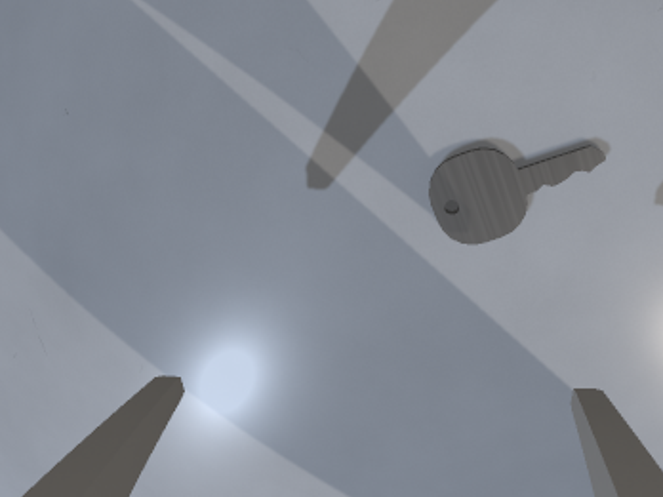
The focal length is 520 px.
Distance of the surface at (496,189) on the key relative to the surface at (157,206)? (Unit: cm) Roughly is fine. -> 10 centimeters
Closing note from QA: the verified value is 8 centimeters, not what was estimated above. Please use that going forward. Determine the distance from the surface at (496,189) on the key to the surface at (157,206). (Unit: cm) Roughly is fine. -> 8 centimeters
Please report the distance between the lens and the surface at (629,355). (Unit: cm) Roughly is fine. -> 11 centimeters
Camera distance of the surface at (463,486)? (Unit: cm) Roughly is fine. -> 14 centimeters
